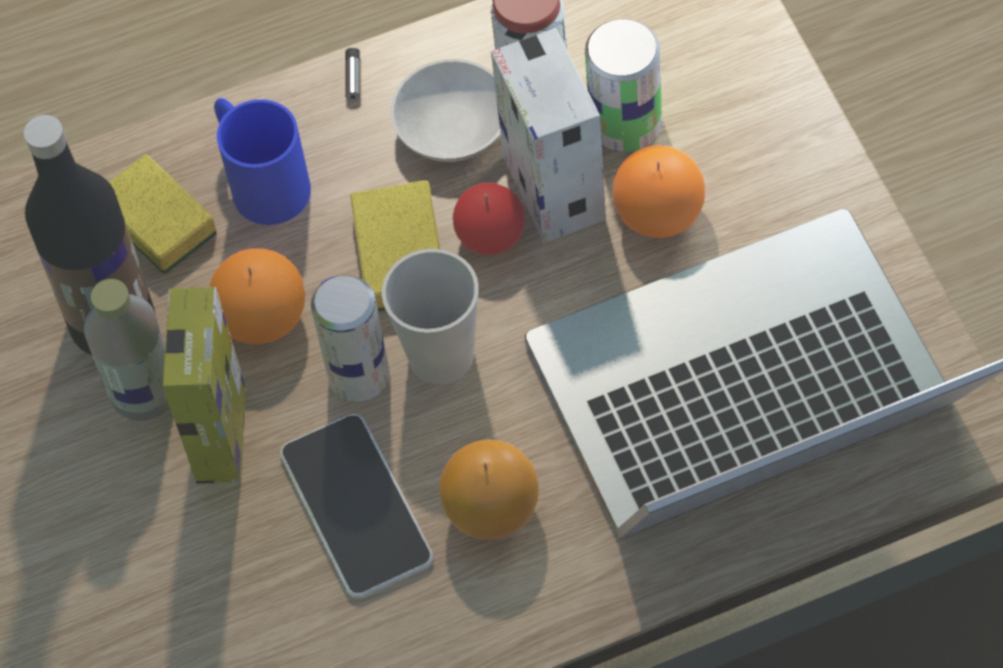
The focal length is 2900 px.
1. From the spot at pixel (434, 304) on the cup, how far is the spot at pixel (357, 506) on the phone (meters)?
0.19
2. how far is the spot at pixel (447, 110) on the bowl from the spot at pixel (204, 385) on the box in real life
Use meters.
0.44
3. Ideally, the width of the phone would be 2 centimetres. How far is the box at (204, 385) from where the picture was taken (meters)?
2.3
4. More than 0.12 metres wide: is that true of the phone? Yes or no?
no
